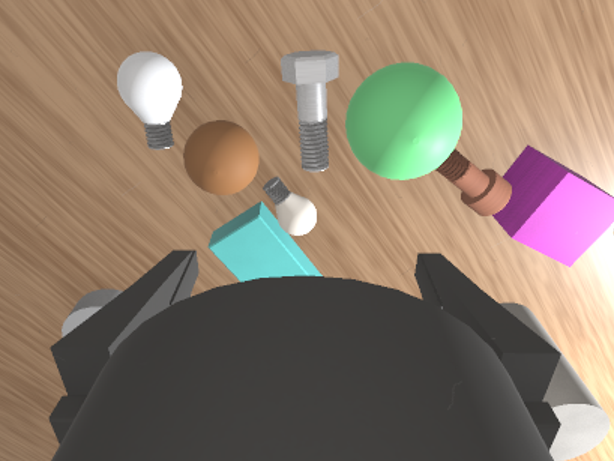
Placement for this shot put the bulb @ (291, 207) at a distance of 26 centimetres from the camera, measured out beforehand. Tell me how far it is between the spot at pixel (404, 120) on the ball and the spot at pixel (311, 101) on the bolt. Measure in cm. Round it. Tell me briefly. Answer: 6 centimetres
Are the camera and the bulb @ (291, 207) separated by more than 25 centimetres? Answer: yep
